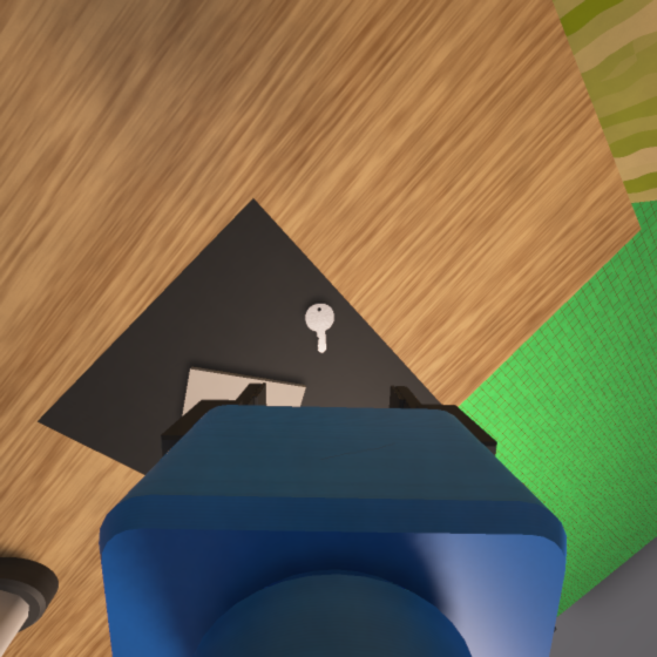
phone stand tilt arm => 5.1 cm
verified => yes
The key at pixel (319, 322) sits 24.6 cm from the camera.
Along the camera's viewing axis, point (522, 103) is 22.5 cm out.
